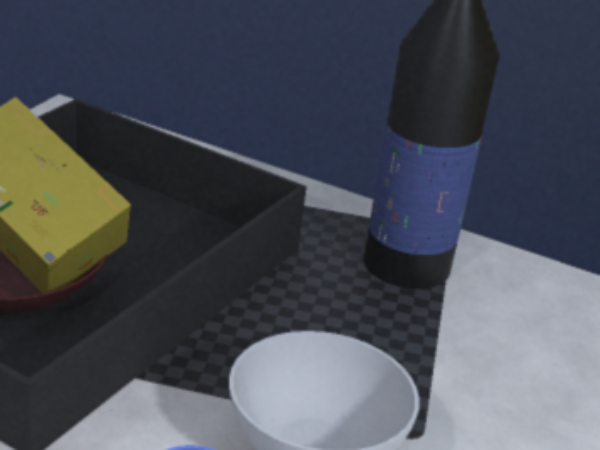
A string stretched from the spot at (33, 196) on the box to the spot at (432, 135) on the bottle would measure 361 millimeters.
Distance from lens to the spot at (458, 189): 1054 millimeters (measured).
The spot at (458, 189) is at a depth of 1054 millimeters.
